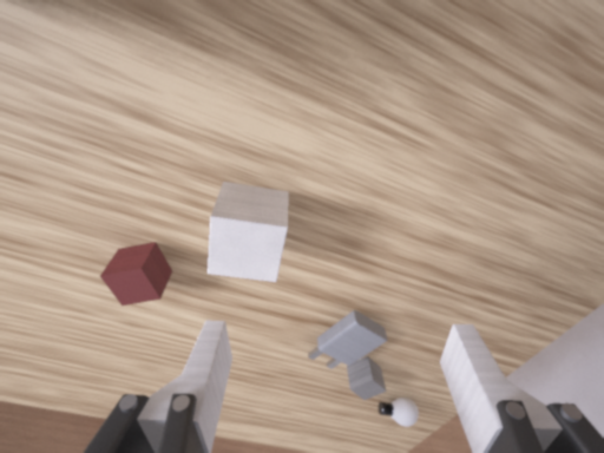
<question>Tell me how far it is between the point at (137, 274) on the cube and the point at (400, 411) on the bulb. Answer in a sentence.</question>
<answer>Measured in 3D, the distance from the point at (137, 274) on the cube to the point at (400, 411) on the bulb is 27.8 cm.</answer>
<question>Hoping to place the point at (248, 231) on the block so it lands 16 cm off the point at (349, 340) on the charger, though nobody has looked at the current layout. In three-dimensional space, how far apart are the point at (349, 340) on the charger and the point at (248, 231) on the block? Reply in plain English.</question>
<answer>Straight-line distance, the point at (349, 340) on the charger to the point at (248, 231) on the block: 14.6 cm.</answer>
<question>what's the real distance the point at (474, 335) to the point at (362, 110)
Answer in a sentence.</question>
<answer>The segment joining the point at (474, 335) and the point at (362, 110) has a length of 12.4 cm.</answer>
